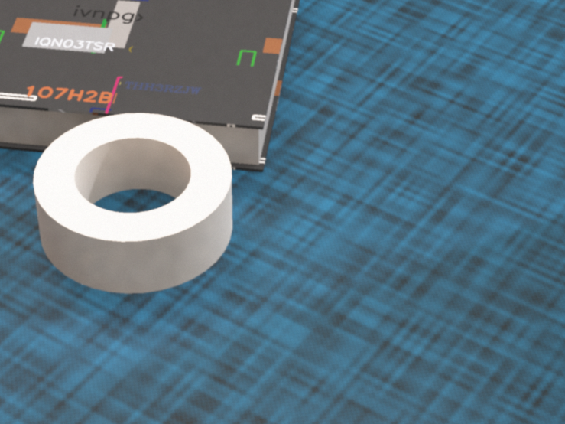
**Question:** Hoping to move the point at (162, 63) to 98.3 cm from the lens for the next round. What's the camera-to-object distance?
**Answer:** ~47.1 cm

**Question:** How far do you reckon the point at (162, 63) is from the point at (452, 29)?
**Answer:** ~10.2 cm

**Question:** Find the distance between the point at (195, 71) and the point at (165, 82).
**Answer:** ~1 cm

